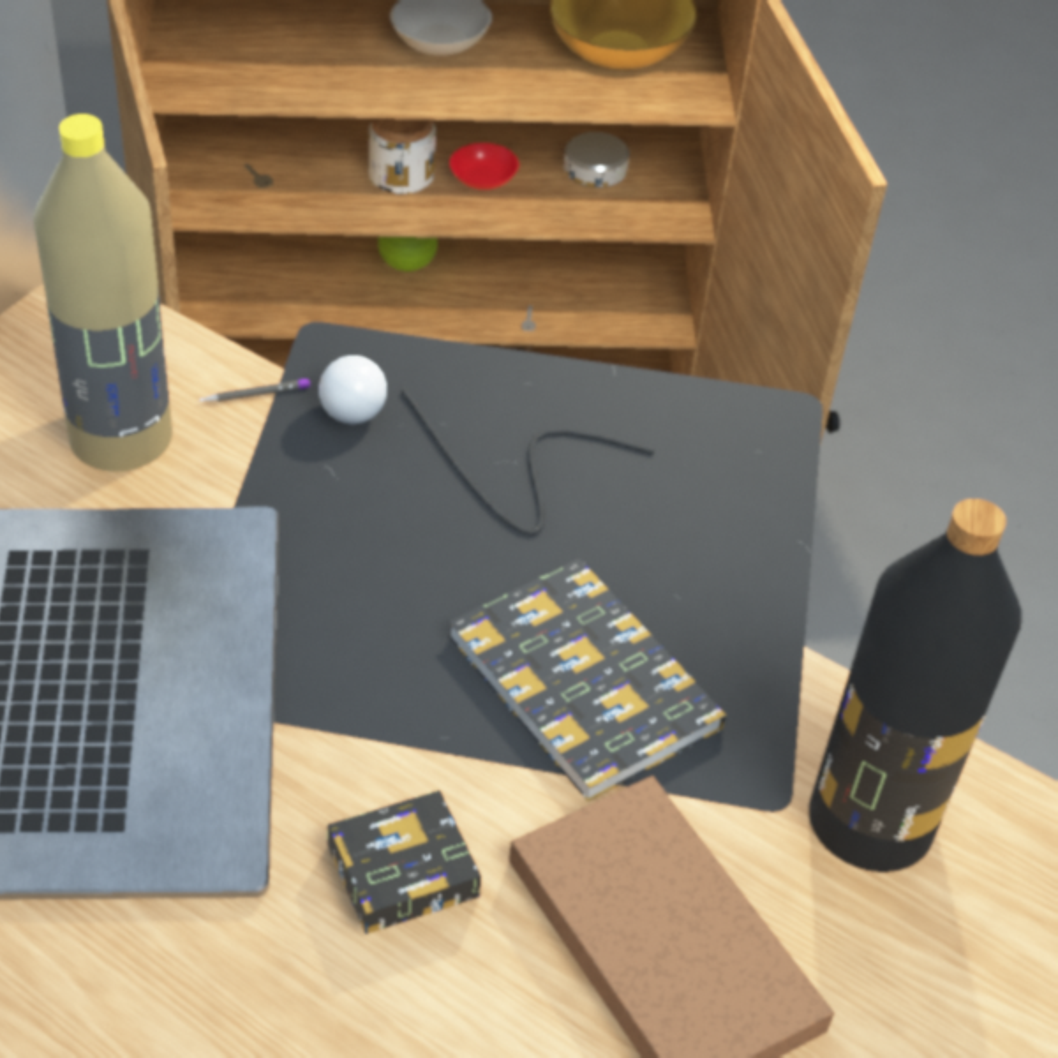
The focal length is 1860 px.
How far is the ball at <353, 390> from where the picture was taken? approx. 5.1 feet
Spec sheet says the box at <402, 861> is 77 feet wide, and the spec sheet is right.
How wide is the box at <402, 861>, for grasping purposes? Roughly 0.3 feet. The 77 feet figure must have the wrong number or unit.
